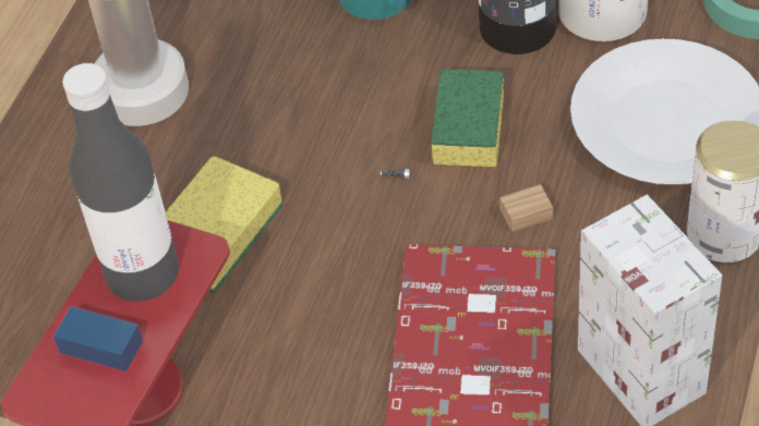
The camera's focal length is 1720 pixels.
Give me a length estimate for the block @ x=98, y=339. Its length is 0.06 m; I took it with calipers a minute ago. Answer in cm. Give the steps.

Actual size ≈ 6.0 cm (given)
So the length is 6.0 cm.
